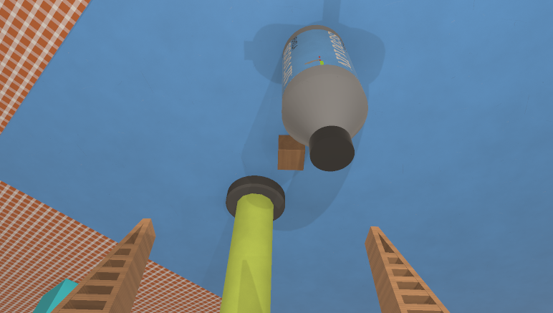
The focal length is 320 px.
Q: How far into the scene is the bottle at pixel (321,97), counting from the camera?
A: I'd estimate 9 in.
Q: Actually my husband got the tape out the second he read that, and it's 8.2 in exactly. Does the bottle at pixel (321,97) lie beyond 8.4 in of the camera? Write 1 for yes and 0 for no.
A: 0
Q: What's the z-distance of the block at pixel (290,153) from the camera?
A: 14.1 in from the camera.
